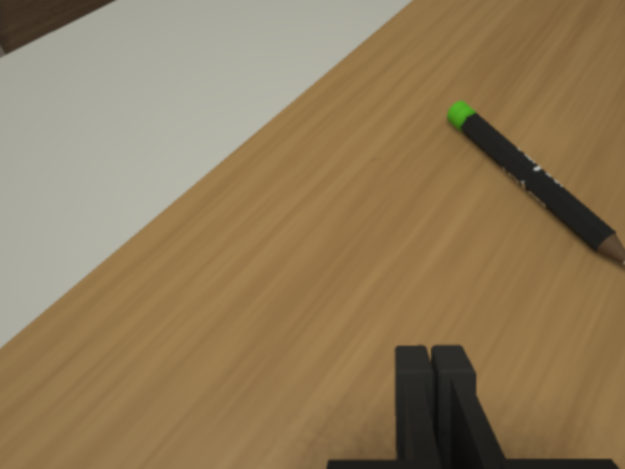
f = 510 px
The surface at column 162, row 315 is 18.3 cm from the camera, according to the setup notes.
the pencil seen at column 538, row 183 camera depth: 20 cm
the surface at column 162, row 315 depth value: 18.3 cm
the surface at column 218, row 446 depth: 15.4 cm
